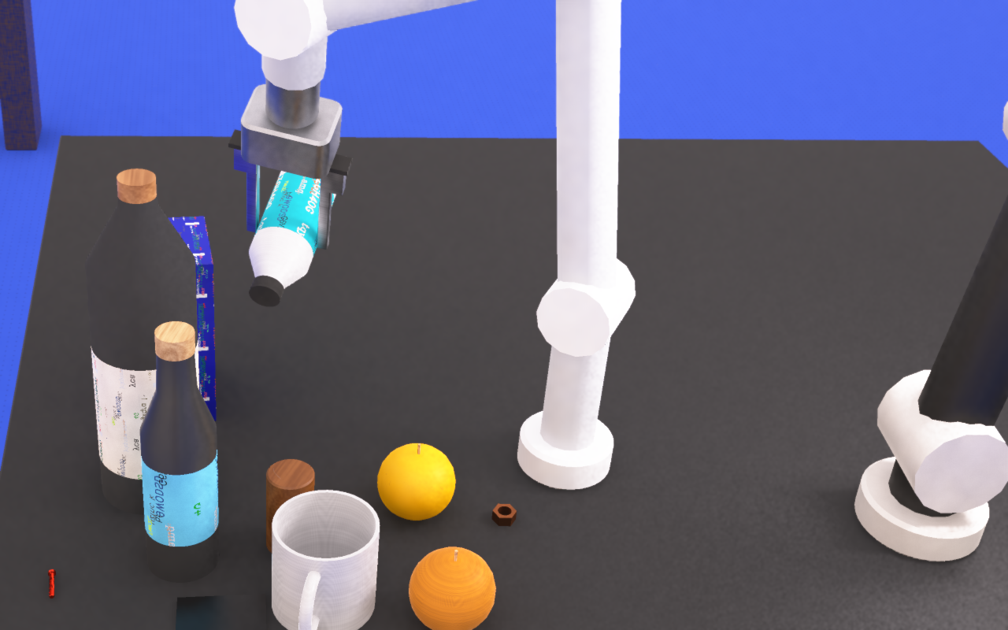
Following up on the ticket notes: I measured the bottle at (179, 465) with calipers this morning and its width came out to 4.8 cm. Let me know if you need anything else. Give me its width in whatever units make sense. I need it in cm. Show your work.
Real size = 4.8 cm, as given
No estimate is needed, so the answer is 4.8 cm.
